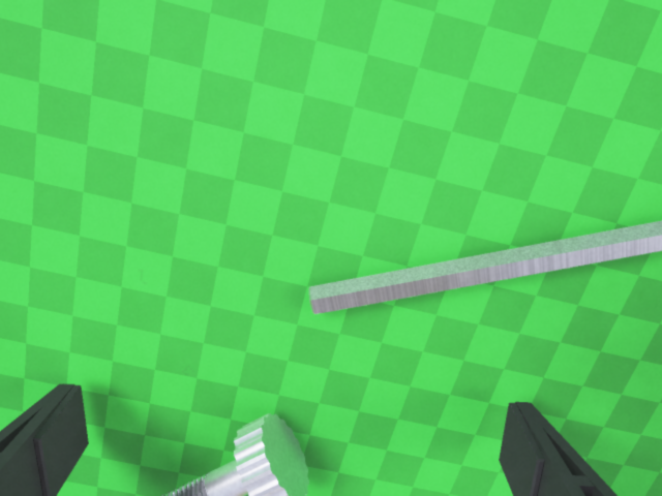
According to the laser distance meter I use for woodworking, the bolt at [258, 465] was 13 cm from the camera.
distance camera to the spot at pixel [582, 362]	14 cm.
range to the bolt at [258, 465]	13 cm.
